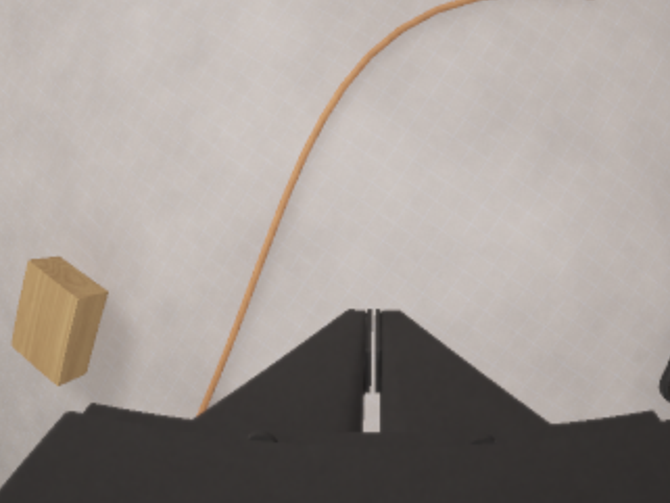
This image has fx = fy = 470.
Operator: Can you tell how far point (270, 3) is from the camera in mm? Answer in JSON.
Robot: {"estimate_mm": 208}
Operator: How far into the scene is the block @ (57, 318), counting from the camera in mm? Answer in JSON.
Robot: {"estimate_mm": 220}
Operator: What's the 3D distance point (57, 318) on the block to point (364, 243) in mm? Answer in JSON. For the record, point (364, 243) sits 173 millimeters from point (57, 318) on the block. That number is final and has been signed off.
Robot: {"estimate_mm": 173}
